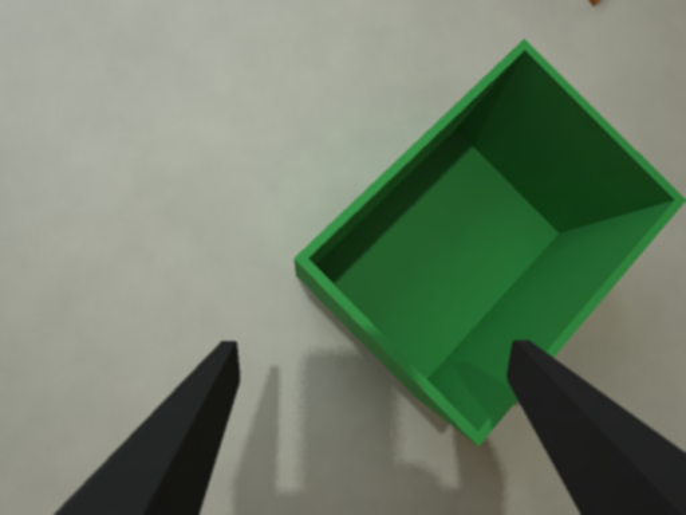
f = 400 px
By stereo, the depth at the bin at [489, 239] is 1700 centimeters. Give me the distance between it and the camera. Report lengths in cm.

It looks closer to 20.1 centimeters, so I'd double-check that 1700 centimeters.

